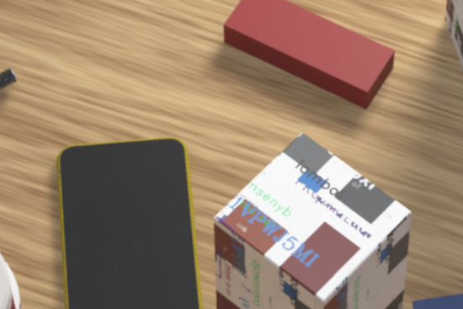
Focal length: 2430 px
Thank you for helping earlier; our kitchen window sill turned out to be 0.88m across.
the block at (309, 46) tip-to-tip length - 0.1m
